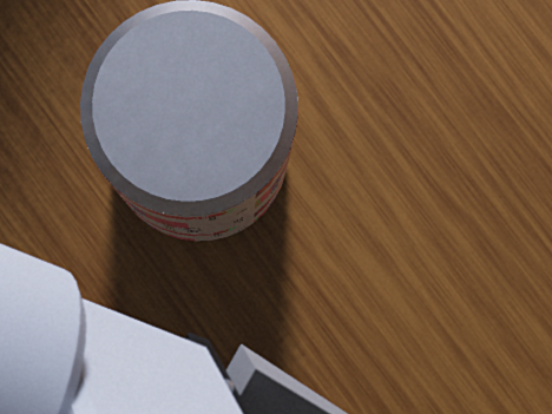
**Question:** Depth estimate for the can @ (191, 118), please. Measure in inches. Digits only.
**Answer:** 18.5

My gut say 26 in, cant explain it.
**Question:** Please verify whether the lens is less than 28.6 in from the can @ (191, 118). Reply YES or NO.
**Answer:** YES

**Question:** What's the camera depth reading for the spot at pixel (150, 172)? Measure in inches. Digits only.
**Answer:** 18.4

